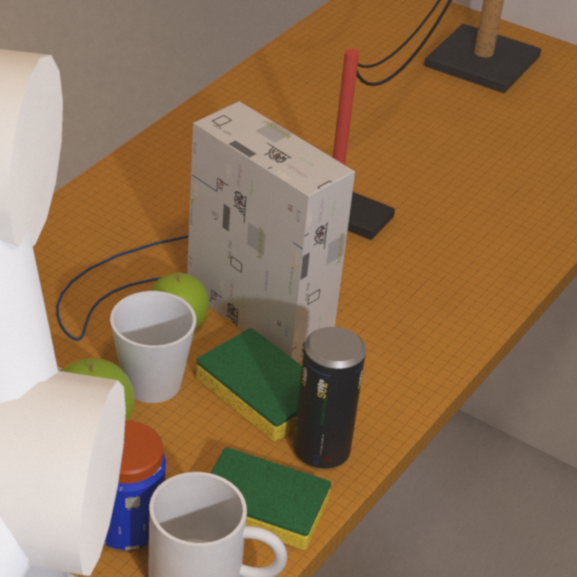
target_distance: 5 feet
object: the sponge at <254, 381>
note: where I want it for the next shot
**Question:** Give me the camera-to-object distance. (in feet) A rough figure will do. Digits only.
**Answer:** 4

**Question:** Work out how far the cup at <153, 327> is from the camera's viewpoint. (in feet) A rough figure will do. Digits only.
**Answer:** 4

